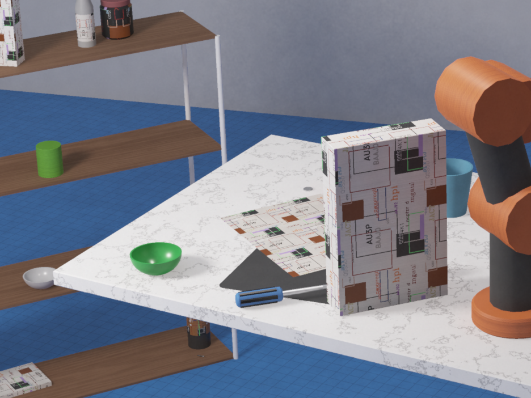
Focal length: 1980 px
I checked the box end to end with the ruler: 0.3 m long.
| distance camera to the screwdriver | 3.2 m |
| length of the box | 0.3 m |
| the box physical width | 0.2 m |
